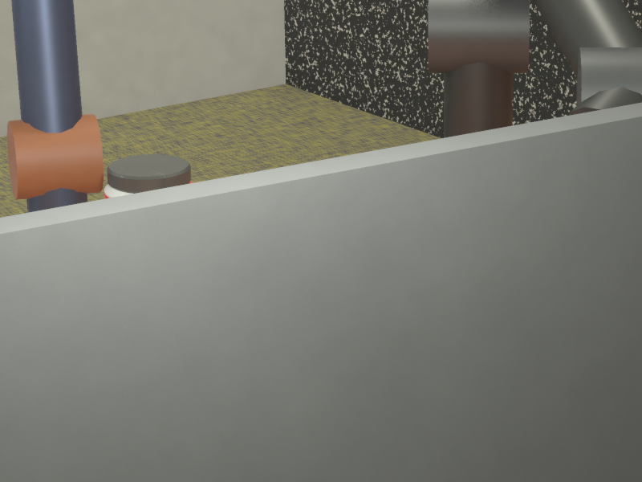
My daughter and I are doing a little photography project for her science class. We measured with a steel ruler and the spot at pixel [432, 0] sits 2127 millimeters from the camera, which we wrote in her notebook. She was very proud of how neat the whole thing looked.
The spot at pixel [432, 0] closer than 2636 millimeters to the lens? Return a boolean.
true
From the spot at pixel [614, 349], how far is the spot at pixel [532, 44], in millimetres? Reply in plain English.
As the crow flies, the spot at pixel [614, 349] to the spot at pixel [532, 44] is 3992 millimeters.
